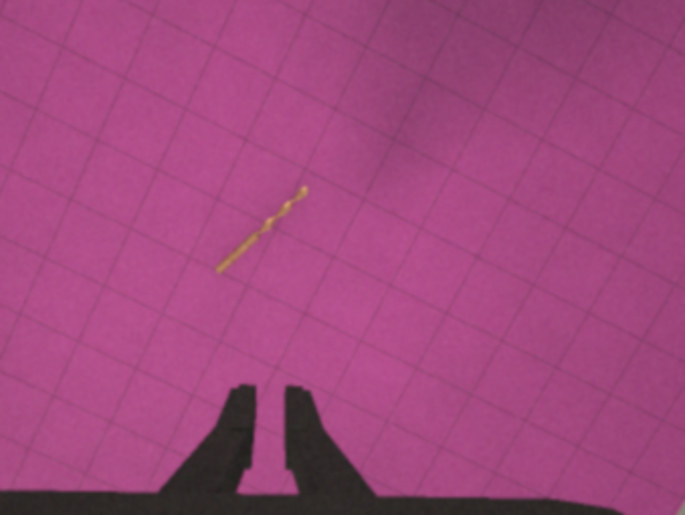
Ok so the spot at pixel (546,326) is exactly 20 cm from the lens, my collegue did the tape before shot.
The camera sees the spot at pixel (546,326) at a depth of 20 cm.
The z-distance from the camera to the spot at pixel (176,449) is 19 cm.
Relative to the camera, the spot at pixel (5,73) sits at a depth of 16 cm.
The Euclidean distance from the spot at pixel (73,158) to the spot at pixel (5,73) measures 4 cm.
